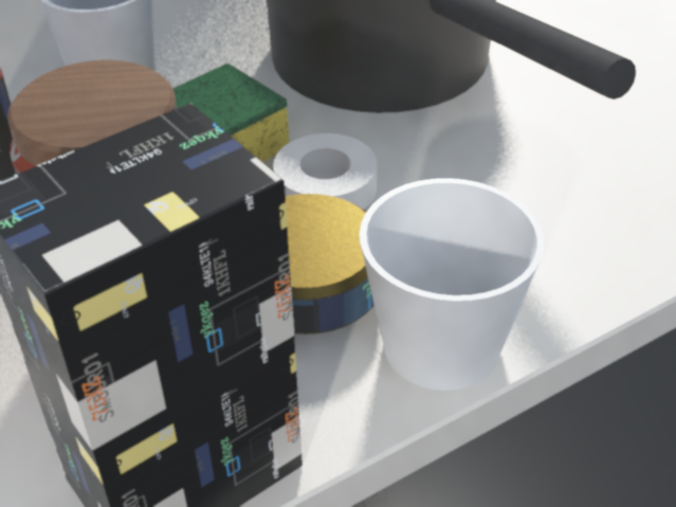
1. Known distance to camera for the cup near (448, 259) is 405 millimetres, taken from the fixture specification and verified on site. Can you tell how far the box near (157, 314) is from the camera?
Roughly 265 millimetres.
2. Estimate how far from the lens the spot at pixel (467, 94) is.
Roughly 543 millimetres.
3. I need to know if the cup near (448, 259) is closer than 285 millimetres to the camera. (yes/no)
No.
